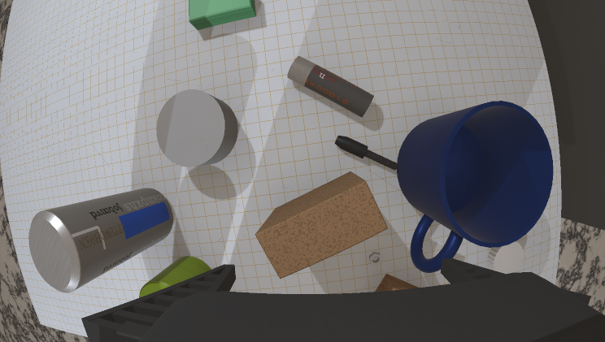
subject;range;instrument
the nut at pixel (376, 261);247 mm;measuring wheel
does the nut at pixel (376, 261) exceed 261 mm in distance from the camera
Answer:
No.
